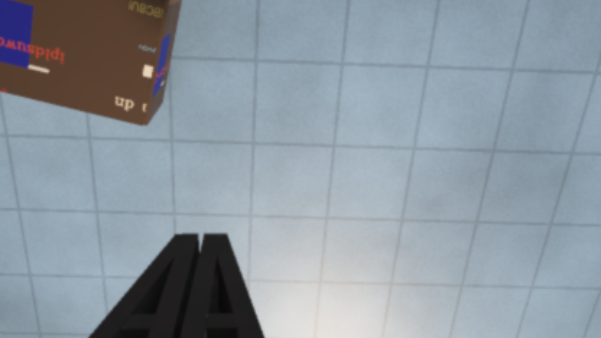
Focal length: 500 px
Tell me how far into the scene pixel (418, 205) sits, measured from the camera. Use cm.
17.8 cm

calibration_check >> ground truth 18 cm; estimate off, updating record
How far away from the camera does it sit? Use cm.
18 cm

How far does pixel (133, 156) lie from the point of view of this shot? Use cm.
16.4 cm

